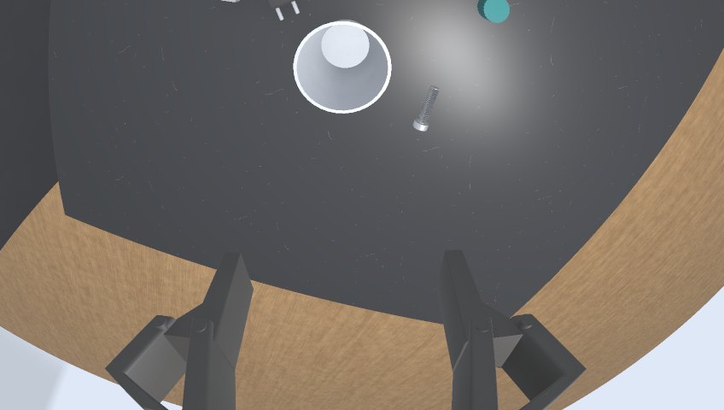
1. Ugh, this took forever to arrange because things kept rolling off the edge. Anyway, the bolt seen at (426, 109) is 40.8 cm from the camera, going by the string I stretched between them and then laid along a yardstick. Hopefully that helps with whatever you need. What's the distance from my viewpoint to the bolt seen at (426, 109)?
40.8 cm
